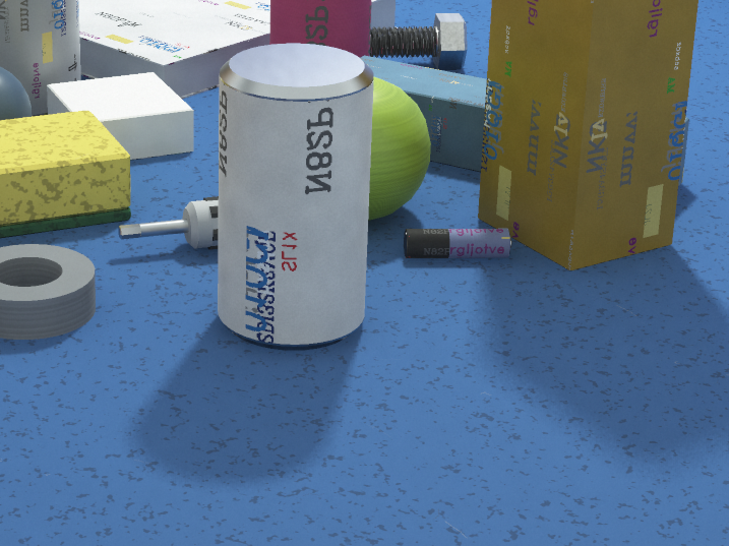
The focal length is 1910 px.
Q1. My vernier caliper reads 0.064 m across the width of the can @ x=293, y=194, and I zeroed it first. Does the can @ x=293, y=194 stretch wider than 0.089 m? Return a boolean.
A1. false

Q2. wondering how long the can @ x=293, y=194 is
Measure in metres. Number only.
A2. 0.133

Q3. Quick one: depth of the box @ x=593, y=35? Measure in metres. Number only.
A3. 0.861

